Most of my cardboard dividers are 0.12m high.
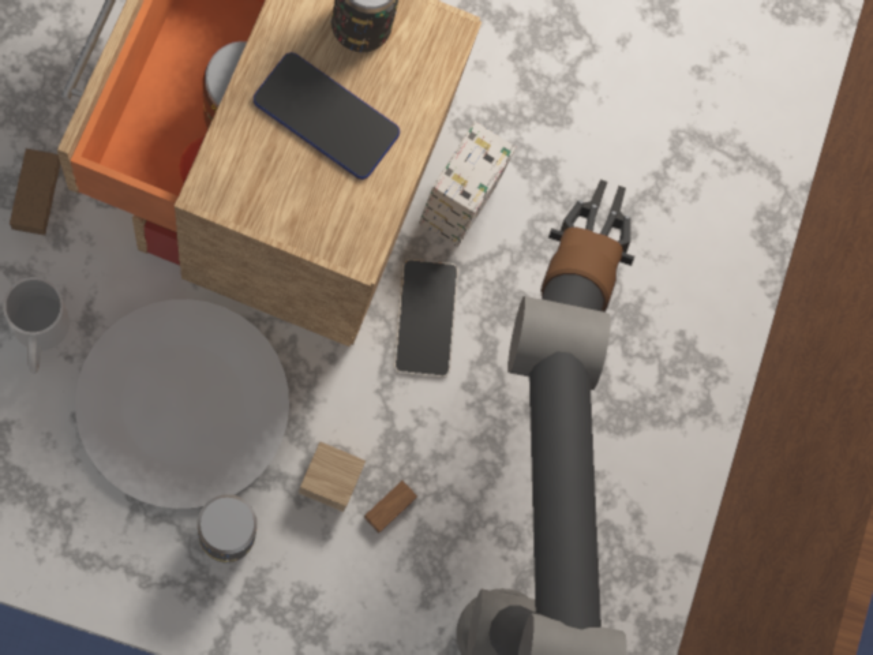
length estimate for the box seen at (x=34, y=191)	0.1m.
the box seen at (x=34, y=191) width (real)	0.04m.
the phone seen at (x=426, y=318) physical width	0.07m.
